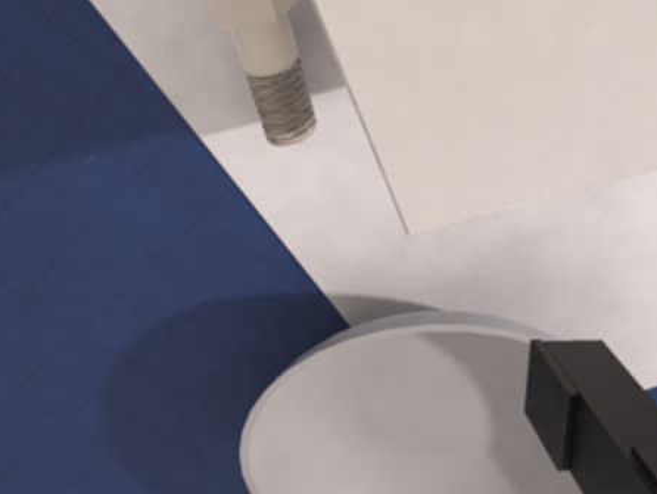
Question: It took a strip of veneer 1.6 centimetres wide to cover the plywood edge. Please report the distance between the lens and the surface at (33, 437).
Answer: Measured from the camera, the surface at (33, 437) is 39 centimetres away.

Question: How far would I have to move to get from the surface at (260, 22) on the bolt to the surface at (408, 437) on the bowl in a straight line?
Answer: The vector from the surface at (260, 22) on the bolt to the surface at (408, 437) on the bowl has a length of 19.4 centimetres.

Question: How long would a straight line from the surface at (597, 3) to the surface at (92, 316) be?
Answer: A straight line from the surface at (597, 3) to the surface at (92, 316) would be 22.7 centimetres long.

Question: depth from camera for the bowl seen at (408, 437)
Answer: The distance from the camera to the bowl seen at (408, 437) is 37 centimetres.

